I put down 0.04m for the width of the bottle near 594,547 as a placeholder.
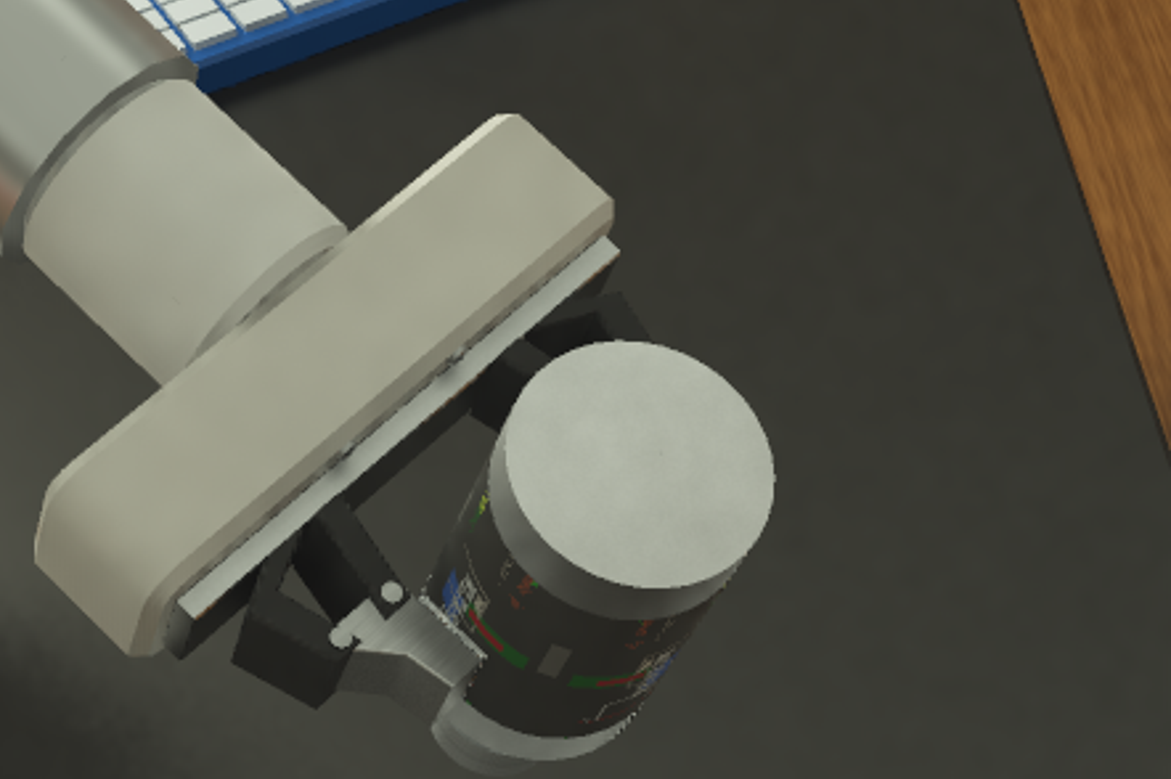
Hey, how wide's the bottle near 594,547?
0.05m
